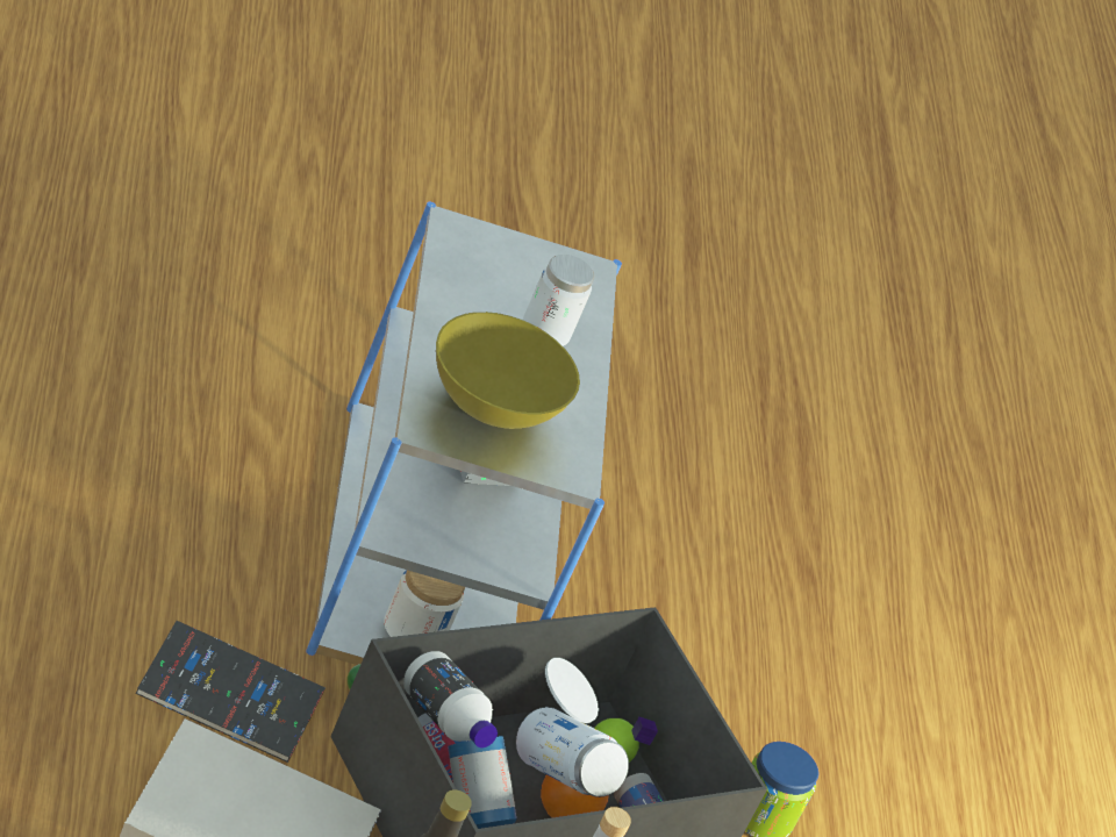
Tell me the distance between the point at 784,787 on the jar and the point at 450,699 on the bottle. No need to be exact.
approximately 0.5 m
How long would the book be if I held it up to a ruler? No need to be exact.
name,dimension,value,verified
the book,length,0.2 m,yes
0.2 m
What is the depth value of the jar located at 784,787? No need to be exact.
approximately 4.3 m
